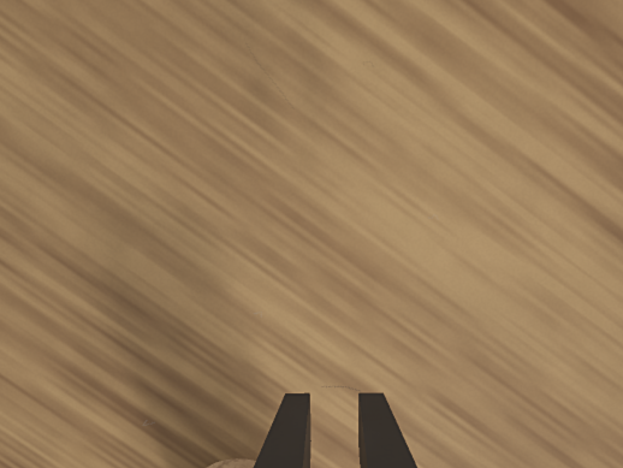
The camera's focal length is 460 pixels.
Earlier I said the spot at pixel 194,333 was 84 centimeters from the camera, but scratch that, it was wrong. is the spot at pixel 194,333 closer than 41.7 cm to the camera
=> Yes.
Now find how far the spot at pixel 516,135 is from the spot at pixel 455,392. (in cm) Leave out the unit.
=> 8.1
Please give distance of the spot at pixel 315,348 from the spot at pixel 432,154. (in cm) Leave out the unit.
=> 6.9
